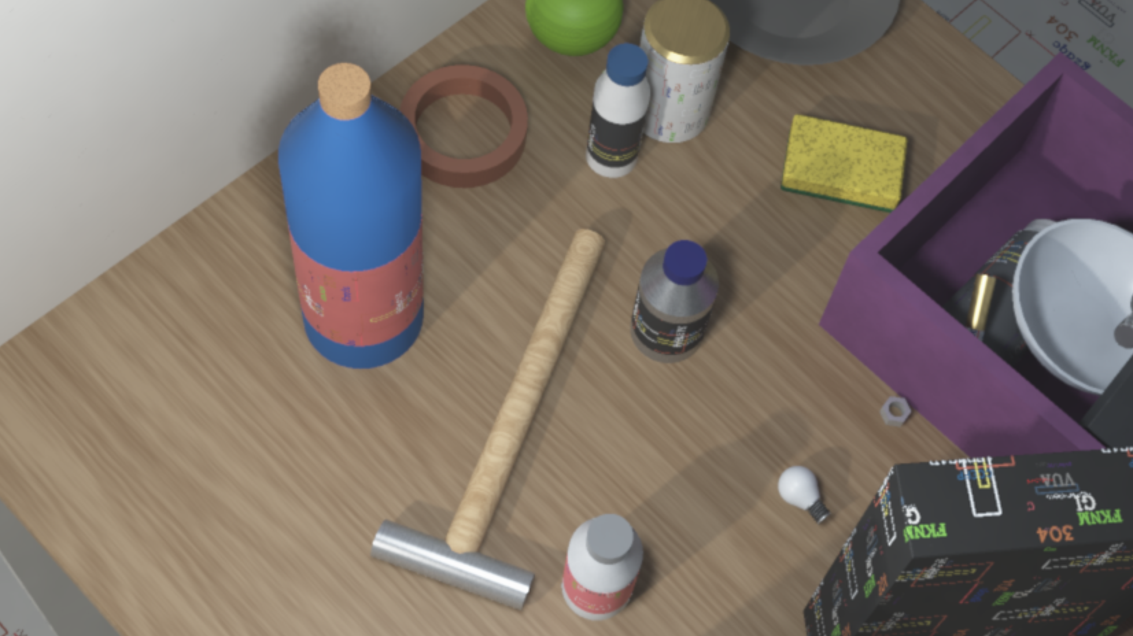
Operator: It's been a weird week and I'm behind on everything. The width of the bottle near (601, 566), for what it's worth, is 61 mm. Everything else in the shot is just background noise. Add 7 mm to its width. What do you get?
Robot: 68 mm
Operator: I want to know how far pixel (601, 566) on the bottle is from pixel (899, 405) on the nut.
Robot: 380 mm
